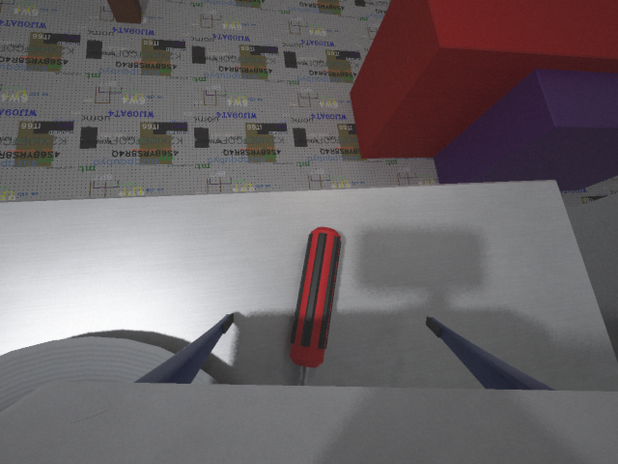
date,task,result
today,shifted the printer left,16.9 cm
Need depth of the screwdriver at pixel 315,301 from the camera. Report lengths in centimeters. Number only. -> 16.7
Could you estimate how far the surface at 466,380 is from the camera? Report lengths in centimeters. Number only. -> 19.2
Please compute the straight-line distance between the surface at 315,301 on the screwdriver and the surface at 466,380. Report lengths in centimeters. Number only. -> 11.2
